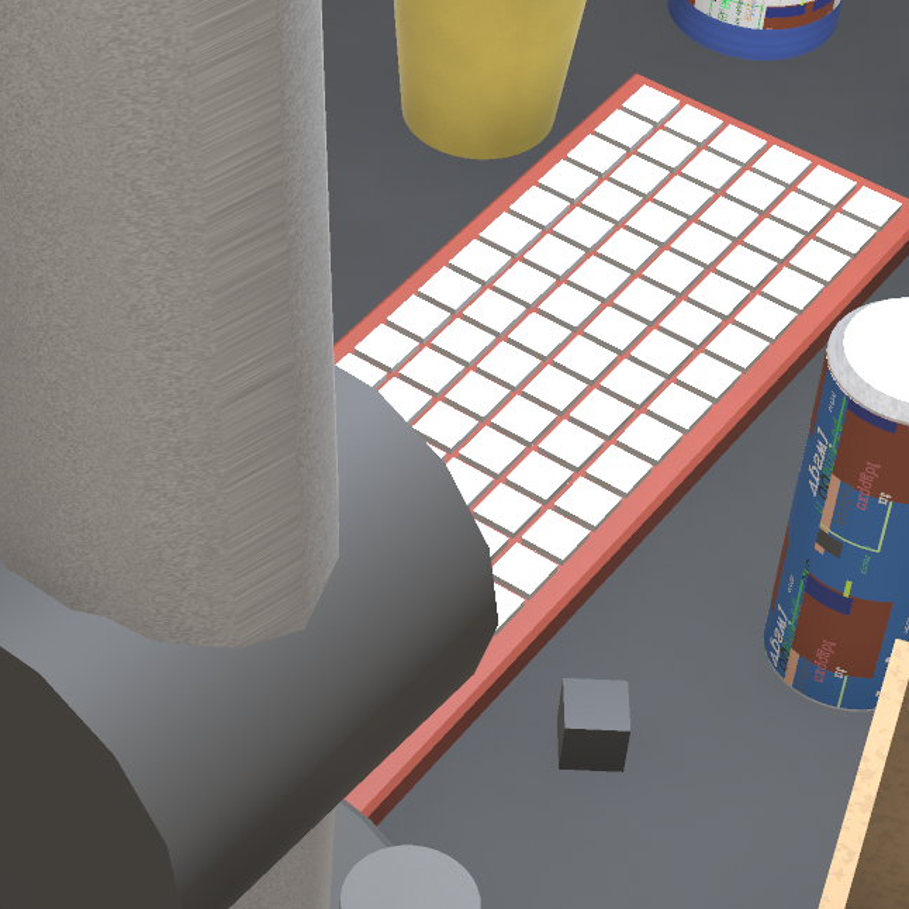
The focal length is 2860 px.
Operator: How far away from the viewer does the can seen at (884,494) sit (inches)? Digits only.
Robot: 32.5
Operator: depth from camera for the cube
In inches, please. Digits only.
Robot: 34.2
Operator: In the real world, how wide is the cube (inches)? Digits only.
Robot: 0.9
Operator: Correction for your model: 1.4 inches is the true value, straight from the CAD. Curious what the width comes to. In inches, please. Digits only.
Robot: 1.4
